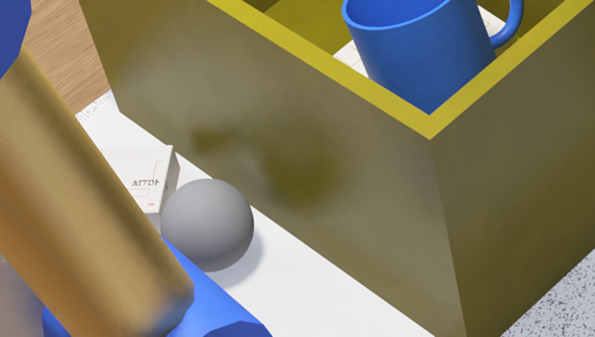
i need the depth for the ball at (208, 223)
Roughly 123.9 cm.
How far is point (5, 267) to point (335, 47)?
Somewhere around 39 cm.
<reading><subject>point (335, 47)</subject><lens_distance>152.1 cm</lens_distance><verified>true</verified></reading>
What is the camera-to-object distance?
From what you told me, 152.1 cm.
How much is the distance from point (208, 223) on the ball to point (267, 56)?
Straight line: 17 cm.
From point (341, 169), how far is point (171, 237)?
I get 16.9 cm.
